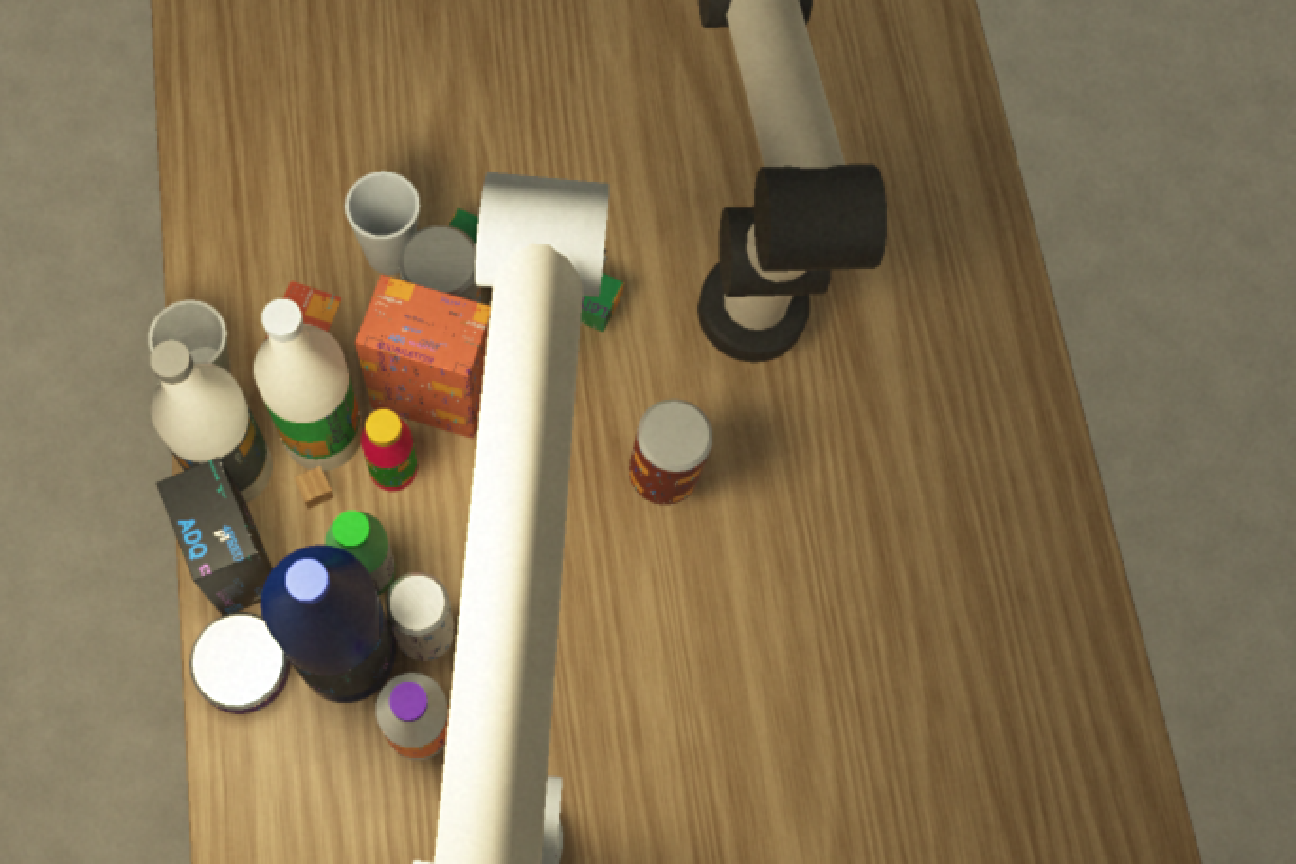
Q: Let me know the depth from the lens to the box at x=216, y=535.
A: 4.5 feet.
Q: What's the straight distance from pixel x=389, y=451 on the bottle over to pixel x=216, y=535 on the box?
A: 0.6 feet.
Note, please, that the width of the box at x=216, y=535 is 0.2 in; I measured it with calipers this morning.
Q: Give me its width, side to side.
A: Roughly 0.2 feet. The 0.2 in figure must have the wrong number or unit.
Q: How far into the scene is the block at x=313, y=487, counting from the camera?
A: 5 feet.
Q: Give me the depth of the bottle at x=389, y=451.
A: 4.7 feet.
